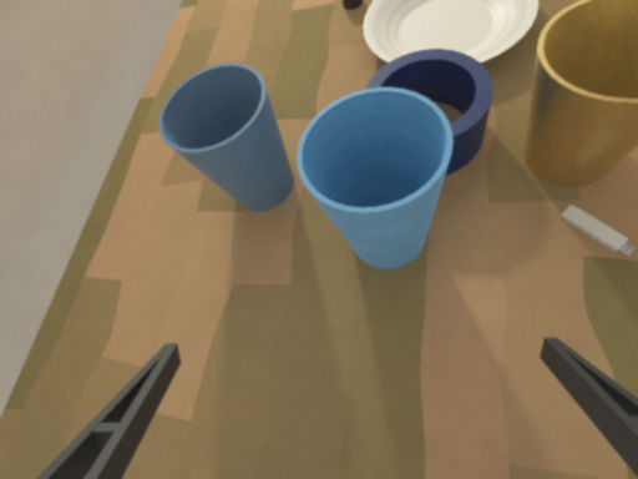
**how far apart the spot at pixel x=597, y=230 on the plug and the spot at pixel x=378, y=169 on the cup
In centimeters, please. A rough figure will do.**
around 16 centimetres

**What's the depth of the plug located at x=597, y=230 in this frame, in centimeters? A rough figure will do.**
around 26 centimetres

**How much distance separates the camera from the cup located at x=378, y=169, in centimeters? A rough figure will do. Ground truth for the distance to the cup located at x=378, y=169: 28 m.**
28 m can't be right. It looks like about 28 centimetres.

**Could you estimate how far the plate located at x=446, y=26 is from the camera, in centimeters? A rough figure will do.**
around 38 centimetres

